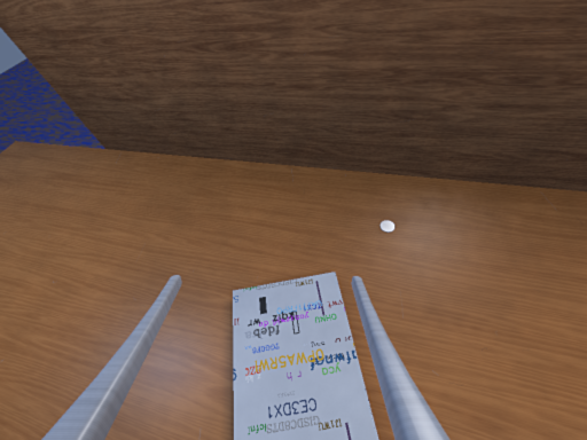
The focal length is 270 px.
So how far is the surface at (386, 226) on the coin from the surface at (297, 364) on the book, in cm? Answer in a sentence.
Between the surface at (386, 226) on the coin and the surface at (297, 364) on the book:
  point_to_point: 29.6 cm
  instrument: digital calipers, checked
From the surface at (386, 226) on the coin to the surface at (297, 364) on the book it is 29.6 cm.
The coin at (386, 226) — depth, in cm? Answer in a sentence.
The distance from the camera to the coin at (386, 226) is 51.6 cm.
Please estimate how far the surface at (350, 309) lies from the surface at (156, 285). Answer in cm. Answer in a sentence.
From the surface at (350, 309) to the surface at (156, 285) it is 35.9 cm.
